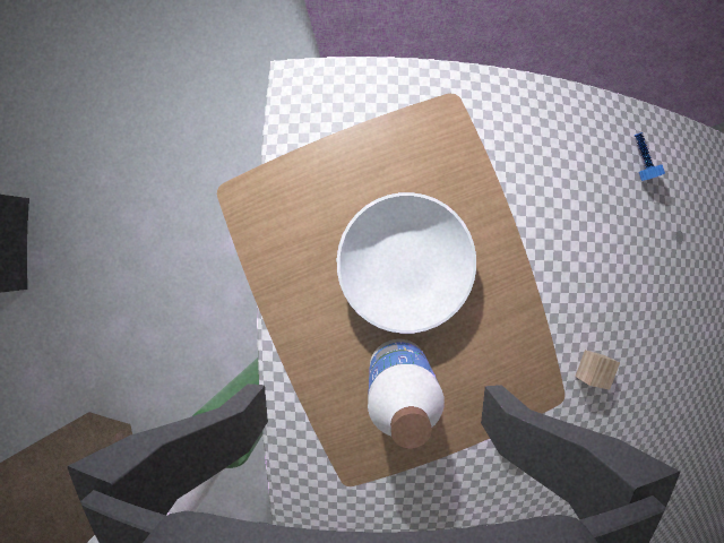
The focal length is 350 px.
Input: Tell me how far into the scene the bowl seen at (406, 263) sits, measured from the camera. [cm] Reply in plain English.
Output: Estimated at 38.5 centimeters.
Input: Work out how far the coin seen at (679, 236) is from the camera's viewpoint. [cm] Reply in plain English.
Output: About 37 centimeters from the camera.
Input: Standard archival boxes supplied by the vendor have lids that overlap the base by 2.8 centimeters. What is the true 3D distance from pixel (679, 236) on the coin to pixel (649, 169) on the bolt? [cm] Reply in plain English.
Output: Around 12.6 centimeters, point to point.
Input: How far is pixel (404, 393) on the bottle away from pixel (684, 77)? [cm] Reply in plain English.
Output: They're about 105.5 centimeters apart.
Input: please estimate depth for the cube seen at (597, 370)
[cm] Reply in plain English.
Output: About 35 centimeters from the camera.
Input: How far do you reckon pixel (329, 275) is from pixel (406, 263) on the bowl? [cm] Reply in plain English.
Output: I'd say 8.6 centimeters.
